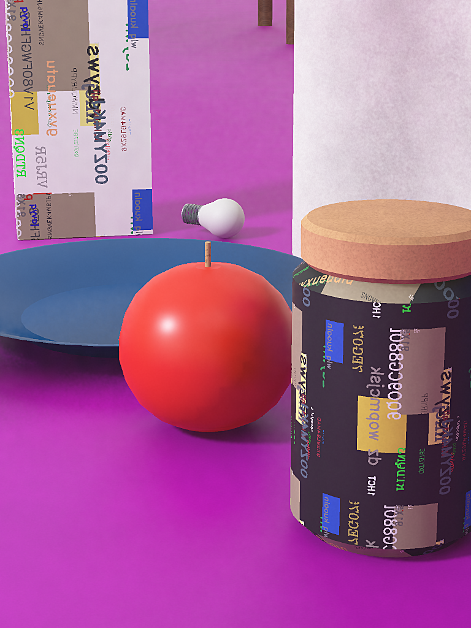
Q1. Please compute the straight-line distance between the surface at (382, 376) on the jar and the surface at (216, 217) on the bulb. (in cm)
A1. 46.4 cm.

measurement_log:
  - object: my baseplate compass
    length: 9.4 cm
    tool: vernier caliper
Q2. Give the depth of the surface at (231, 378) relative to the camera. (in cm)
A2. 52.5 cm.

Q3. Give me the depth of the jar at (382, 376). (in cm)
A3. 42.6 cm.

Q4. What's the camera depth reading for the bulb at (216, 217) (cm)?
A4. 87.8 cm.

